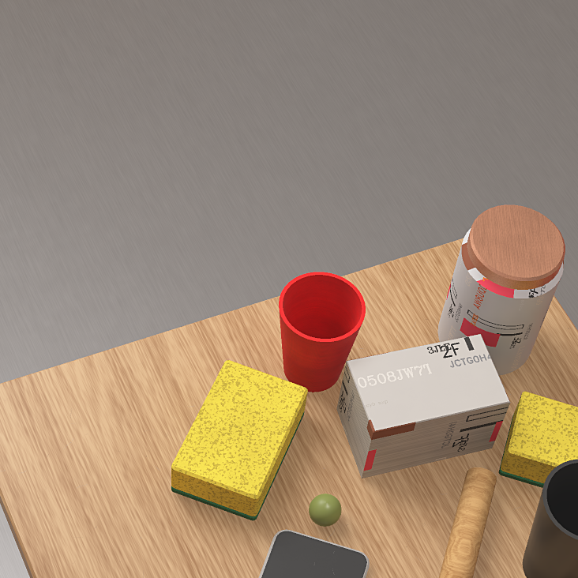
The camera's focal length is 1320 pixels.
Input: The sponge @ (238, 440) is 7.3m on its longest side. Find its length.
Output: About 0.112m, going by the photo. Is 7.3m a typo?
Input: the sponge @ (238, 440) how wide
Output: 0.074m
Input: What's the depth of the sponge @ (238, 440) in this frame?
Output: 1.004m
